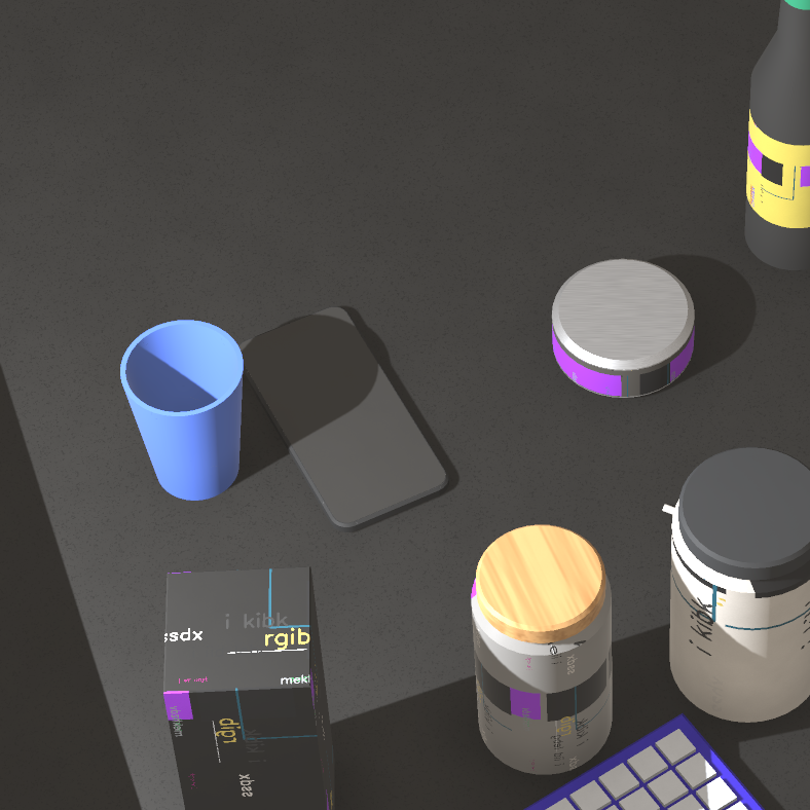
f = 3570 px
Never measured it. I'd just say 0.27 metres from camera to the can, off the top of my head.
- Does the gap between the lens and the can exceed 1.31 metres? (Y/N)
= Y
